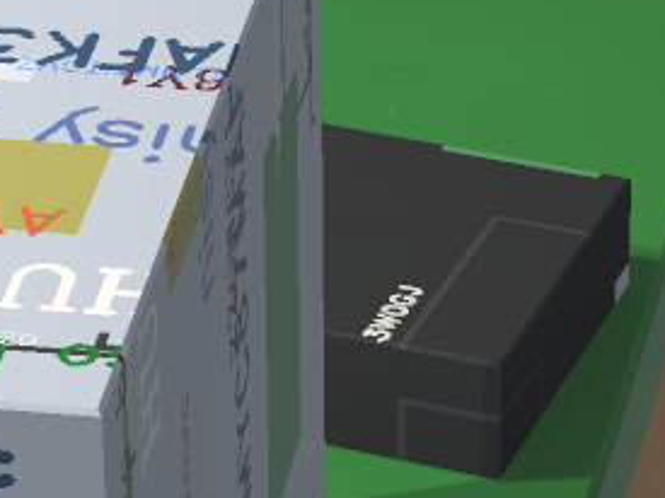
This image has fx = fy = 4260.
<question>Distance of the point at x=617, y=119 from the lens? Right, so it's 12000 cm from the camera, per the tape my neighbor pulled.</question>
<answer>About 100.4 cm, going by the photo. Is 12000 cm a typo?</answer>
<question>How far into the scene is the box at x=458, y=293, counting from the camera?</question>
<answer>about 87.9 cm</answer>
